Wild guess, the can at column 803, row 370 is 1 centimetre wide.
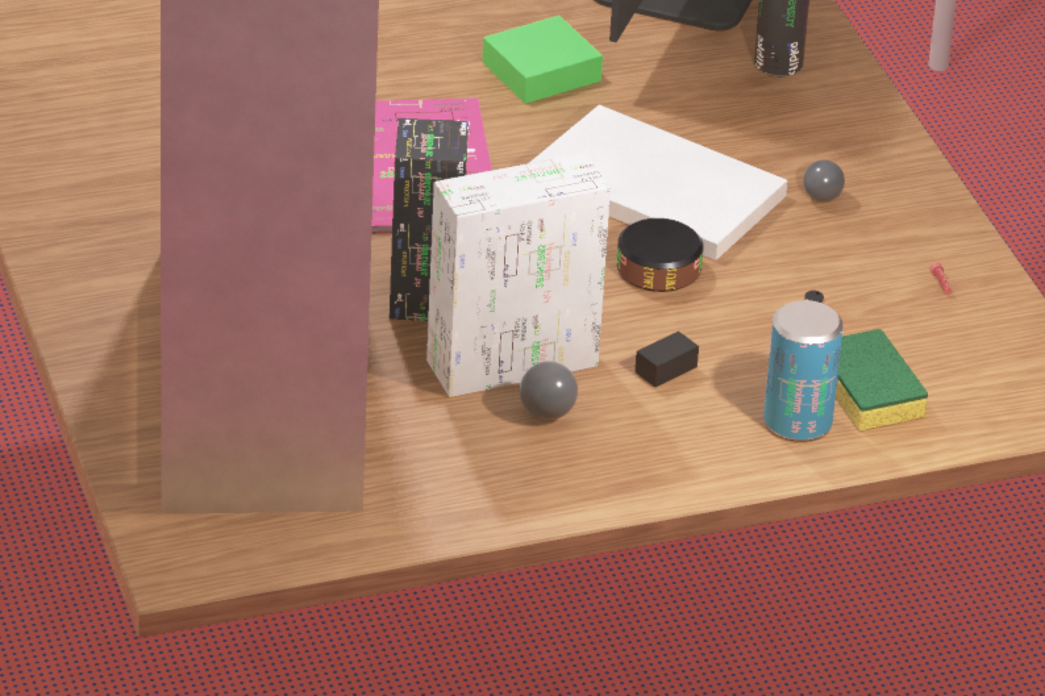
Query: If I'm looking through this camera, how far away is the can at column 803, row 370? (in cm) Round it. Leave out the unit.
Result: 396
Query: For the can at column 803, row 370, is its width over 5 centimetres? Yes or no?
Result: yes
